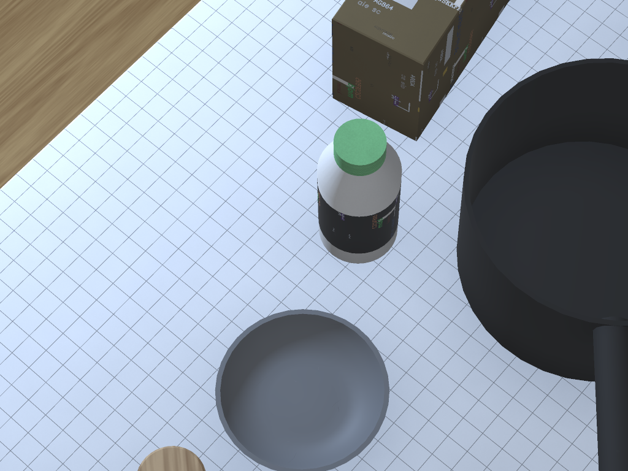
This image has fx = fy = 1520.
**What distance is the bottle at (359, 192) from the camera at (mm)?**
866 mm

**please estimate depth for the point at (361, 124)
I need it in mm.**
857 mm

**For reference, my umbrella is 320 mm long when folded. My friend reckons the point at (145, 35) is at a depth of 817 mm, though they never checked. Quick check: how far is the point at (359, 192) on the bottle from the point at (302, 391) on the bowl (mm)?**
127 mm

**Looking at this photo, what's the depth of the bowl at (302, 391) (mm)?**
903 mm

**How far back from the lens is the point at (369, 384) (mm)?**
897 mm

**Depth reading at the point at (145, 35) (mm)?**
1978 mm

